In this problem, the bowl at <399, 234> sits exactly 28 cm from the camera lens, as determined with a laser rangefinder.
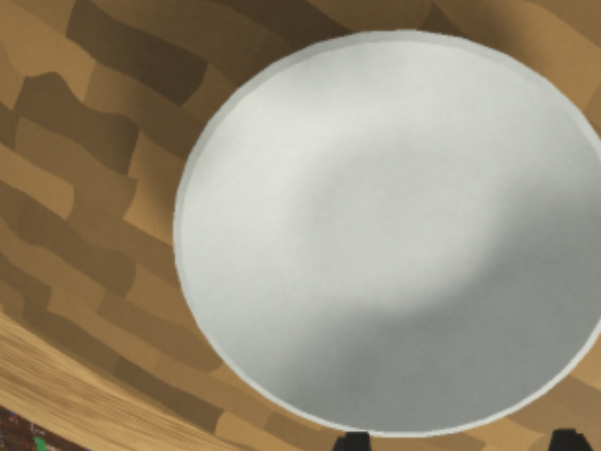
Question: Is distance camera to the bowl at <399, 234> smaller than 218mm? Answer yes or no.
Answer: No

